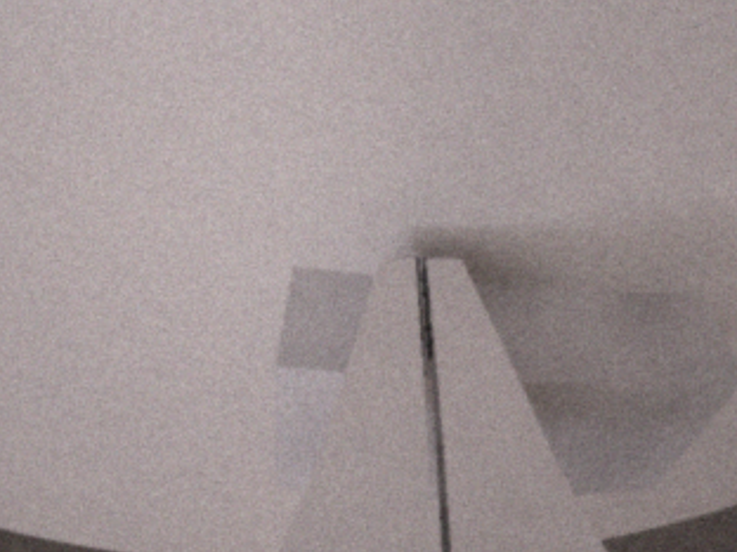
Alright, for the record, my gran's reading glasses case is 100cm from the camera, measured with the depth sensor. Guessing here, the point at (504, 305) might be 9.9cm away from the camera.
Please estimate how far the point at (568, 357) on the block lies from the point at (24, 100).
roughly 13cm
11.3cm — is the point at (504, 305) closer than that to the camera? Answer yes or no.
no
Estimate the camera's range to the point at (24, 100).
roughly 10.7cm
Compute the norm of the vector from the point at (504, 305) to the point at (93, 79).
roughly 10.2cm
